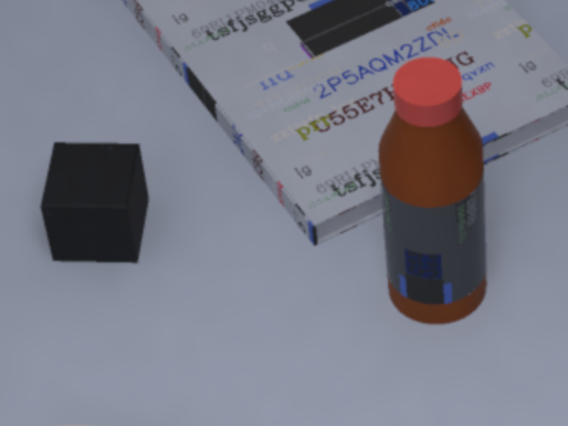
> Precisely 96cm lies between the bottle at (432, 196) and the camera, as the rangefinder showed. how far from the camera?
96cm
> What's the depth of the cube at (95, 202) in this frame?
102.9cm
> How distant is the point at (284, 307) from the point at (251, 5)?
17.2cm
